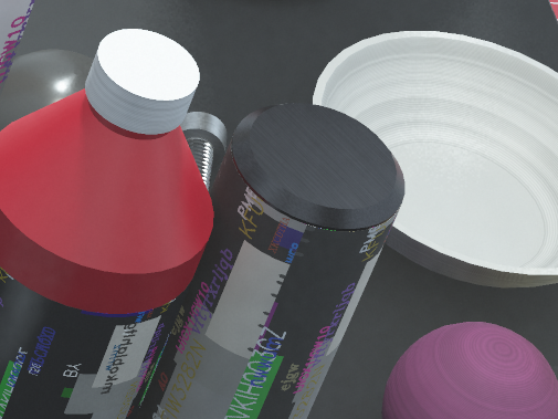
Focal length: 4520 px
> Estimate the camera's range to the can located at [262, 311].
~1.32 meters.
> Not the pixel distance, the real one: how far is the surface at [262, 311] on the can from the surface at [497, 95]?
~0.26 meters.
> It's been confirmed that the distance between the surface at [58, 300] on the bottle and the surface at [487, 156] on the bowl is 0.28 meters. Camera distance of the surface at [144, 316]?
~1.22 meters.
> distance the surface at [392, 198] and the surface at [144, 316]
~0.08 meters.
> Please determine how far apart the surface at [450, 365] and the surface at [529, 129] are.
~0.17 meters.
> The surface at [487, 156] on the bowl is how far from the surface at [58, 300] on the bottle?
0.28 meters.
